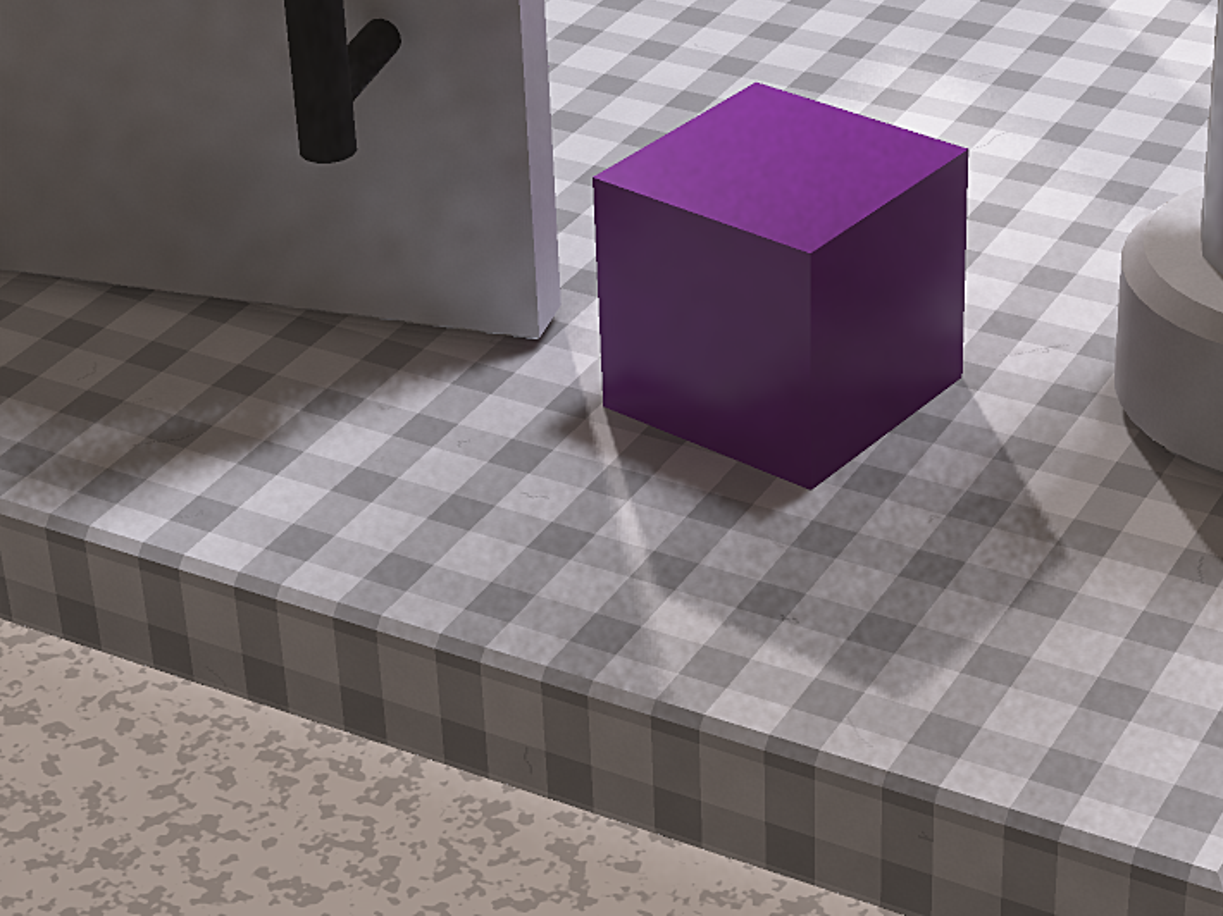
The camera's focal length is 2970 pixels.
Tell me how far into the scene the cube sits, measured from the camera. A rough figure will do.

about 0.54 metres

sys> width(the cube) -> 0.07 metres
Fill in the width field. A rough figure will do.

0.07 metres

